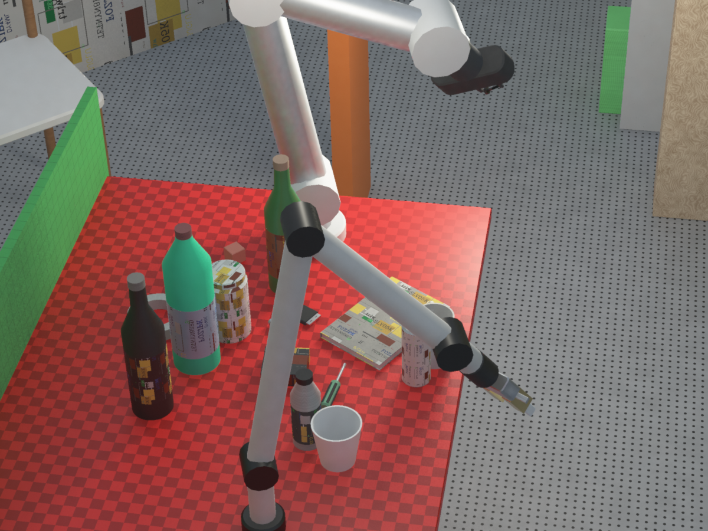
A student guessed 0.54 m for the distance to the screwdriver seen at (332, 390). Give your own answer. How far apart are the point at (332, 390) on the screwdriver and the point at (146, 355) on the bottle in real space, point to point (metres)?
0.35 m

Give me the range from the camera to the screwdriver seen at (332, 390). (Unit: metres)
3.02 m

